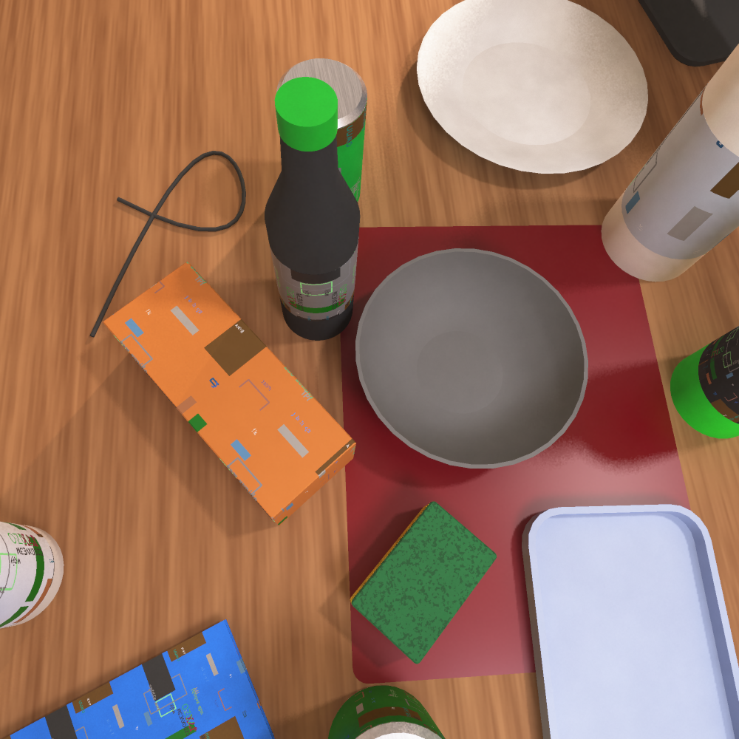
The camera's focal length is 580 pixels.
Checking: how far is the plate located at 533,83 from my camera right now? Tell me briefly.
The depth is 58.5 cm.
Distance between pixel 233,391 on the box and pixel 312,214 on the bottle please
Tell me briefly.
Roughly 14.1 cm in a straight line.
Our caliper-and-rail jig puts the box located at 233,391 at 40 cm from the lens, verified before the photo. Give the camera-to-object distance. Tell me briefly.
No need to estimate: it's 40 cm.
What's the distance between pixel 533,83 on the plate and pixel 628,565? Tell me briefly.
Straight line: 46.1 cm.
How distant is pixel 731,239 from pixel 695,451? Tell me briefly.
21.4 cm
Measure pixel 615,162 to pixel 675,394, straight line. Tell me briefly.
It comes to 23.8 cm.
